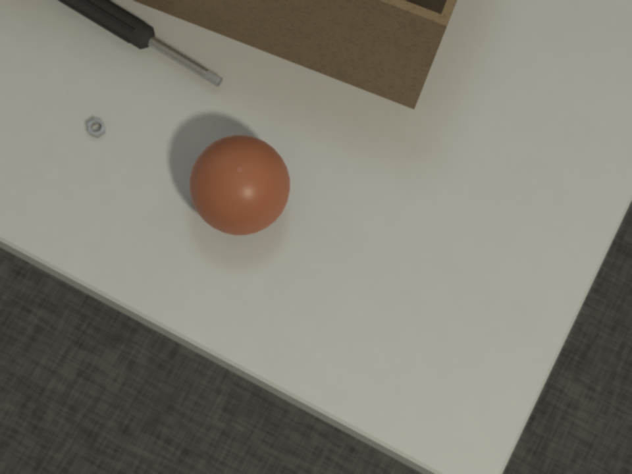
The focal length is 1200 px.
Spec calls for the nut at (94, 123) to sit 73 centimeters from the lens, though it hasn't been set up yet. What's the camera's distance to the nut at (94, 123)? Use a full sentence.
The camera depth at the nut at (94, 123) is 71.1 centimeters.
